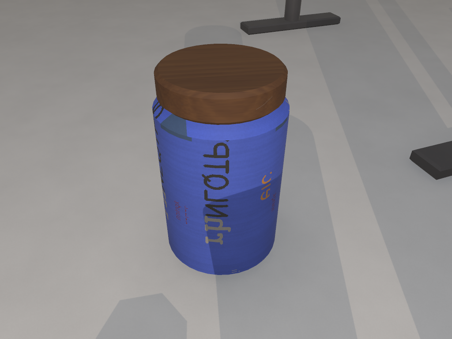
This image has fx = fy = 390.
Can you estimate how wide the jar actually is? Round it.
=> approx. 6 centimetres
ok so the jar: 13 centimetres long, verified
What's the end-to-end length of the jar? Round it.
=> 13 centimetres
